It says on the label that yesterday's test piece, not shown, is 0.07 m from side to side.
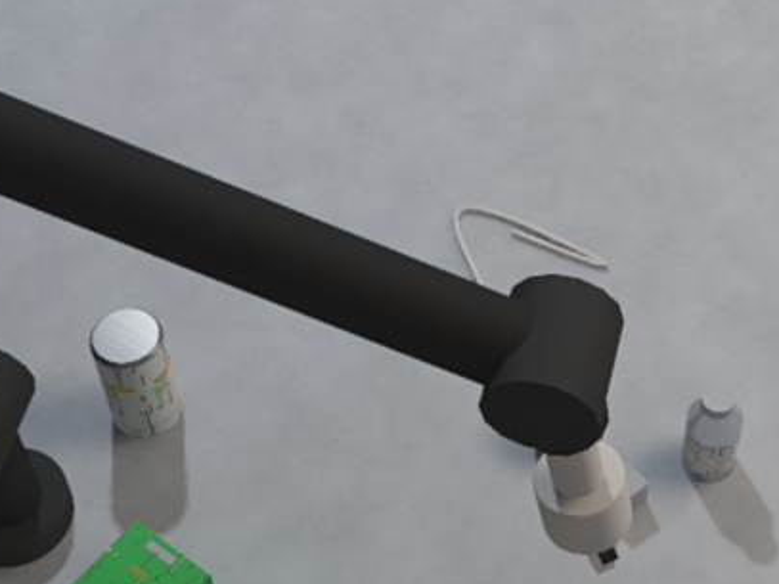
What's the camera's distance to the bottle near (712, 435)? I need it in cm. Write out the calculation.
Physical span ≈ 4.7 cm
Edge pixels: (686, 428), (739, 437)
Span in the image = √((739 - 686)² + (437 - 428)²) = 54 px
Focal length ≈ 1840 px
Depth = focal length · physical span / span in the image = 1840 · 4.7 / 54 = 160.1 cm
